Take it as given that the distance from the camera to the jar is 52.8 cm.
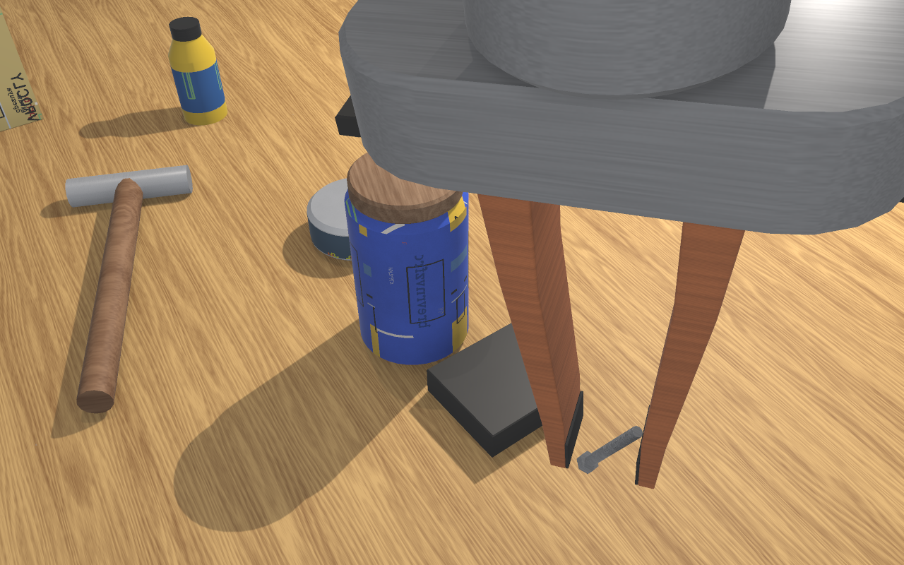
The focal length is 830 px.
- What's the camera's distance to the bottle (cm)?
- Roughly 81.1 cm
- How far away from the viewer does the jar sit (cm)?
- 52.8 cm
